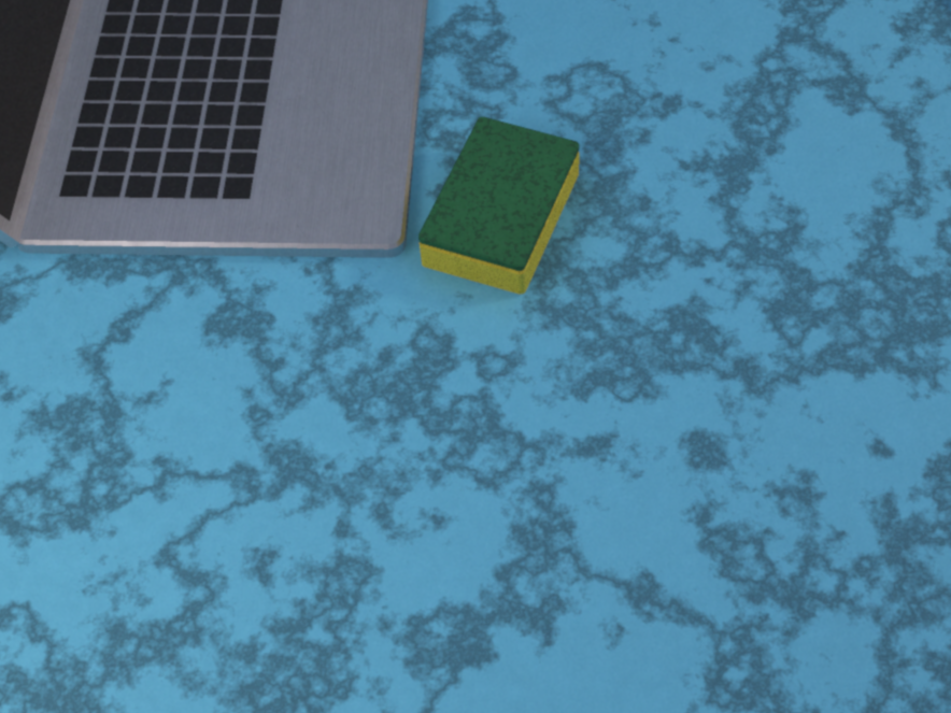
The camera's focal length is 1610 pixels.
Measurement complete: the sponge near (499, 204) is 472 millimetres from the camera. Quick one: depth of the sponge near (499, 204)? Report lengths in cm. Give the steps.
Depth = 47.2 cm (from the question)
So the depth is 47.2 cm.
